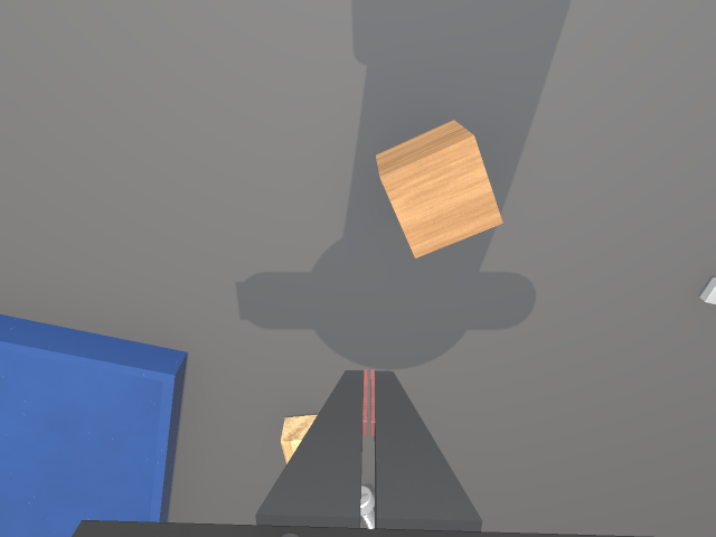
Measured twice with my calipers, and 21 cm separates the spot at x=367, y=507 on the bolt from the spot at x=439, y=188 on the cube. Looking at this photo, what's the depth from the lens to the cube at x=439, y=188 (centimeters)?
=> The camera is separated from the cube at x=439, y=188 by 17 cm.
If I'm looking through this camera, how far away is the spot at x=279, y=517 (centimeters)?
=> In camera coordinates, the spot at x=279, y=517 has a depth of 10 cm.
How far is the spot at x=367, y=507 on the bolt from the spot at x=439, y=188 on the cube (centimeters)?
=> A string stretched from the spot at x=367, y=507 on the bolt to the spot at x=439, y=188 on the cube would measure 21 cm.
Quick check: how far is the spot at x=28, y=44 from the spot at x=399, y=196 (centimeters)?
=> Going straight from the spot at x=28, y=44 to the spot at x=399, y=196 covers 16 cm.
